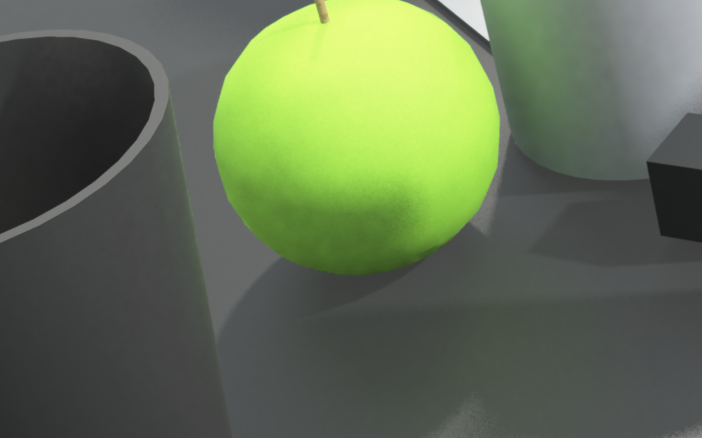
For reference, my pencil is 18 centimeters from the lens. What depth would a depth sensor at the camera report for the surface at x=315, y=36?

about 54.1 centimeters

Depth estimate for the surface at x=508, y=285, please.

about 55.2 centimeters

